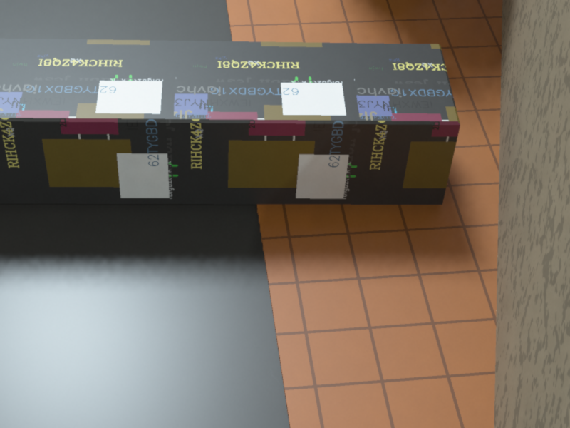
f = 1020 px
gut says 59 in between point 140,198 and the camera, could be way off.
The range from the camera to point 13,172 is 13.1 in.
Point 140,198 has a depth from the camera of 13.6 in.
